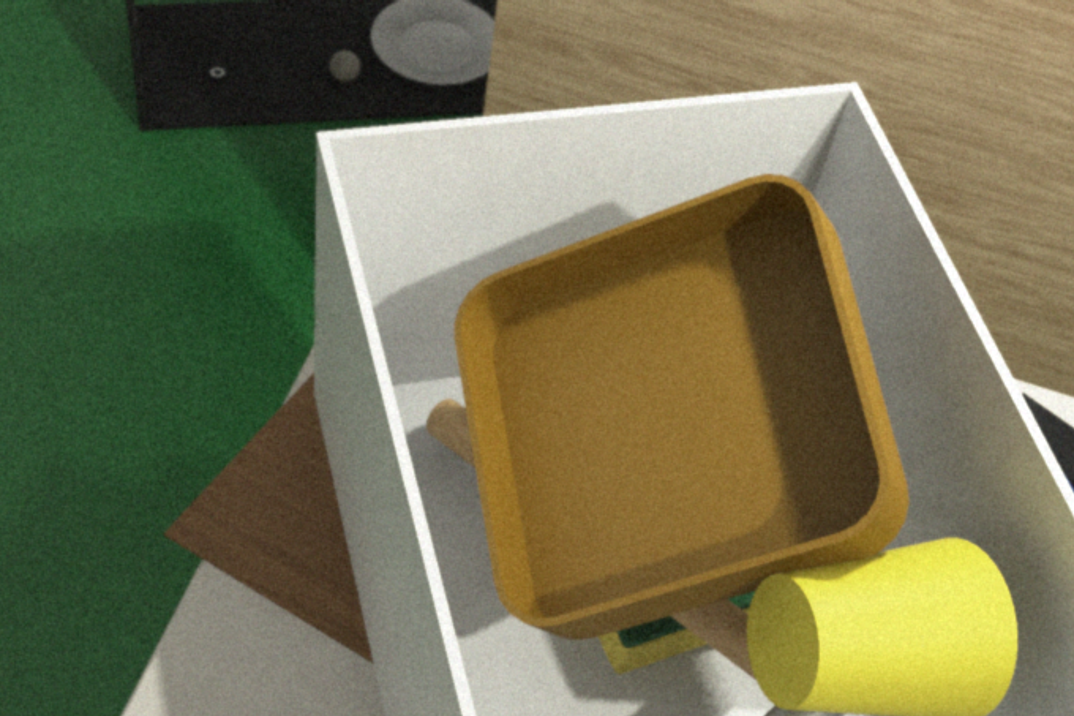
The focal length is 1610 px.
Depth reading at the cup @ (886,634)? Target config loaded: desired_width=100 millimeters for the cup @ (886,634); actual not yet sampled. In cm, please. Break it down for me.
Physical size ≈ 7.5 cm
Edges: (882, 552), (882, 715)
Size in pixels = 715 - 552 = 163 px
Depth = focal length · physical size / size in pixels = 1610 · 7.5 / 163 = 74.1 cm
